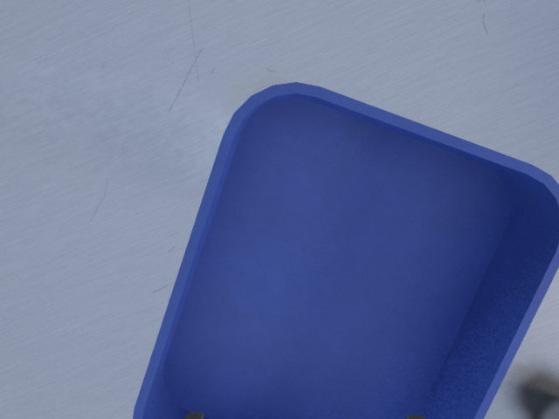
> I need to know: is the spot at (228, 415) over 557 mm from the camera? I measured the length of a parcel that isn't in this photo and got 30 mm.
No.
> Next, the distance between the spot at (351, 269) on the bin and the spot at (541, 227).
123 mm.
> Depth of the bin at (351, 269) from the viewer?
333 mm.
